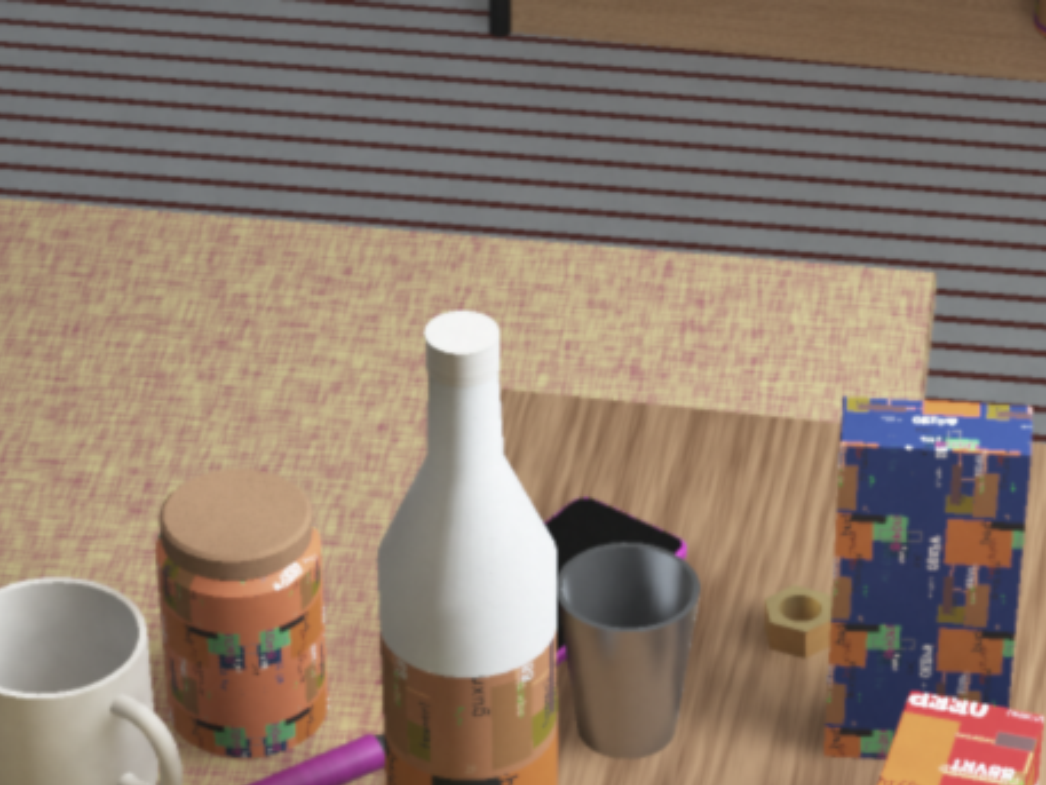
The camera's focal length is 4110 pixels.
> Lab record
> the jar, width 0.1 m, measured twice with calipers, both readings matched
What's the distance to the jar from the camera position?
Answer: Approx. 2.53 m.
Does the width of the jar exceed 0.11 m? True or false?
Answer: False.
